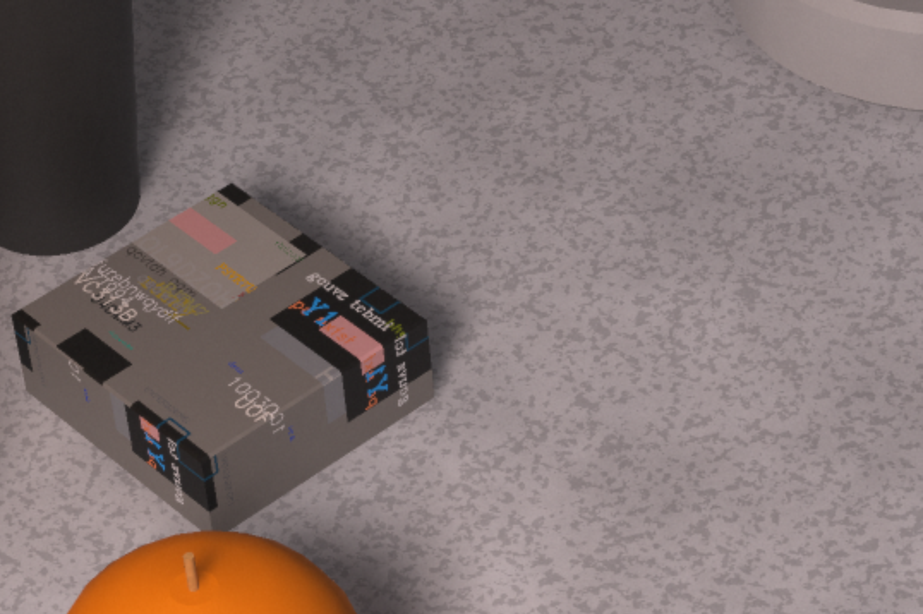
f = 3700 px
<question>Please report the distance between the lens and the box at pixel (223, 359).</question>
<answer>I'd say 95.8 cm.</answer>
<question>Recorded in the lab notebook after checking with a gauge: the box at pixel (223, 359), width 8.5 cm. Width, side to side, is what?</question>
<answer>8.5 cm</answer>
